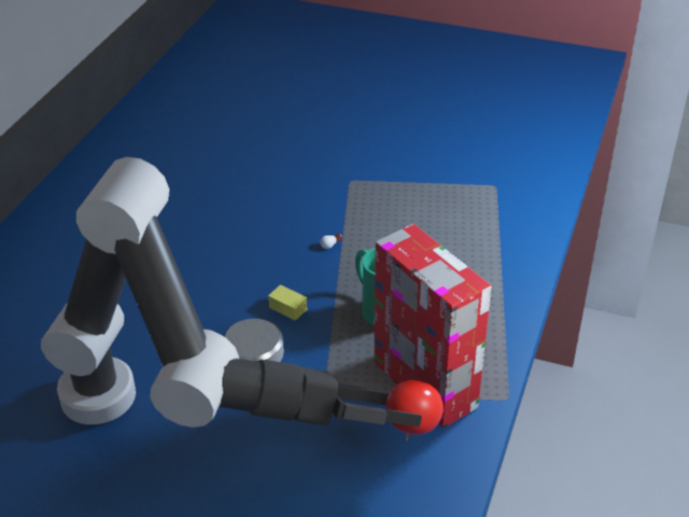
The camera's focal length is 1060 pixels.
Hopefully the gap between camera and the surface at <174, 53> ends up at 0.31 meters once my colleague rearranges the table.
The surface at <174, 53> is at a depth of 2.16 meters.
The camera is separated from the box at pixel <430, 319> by 1.31 meters.
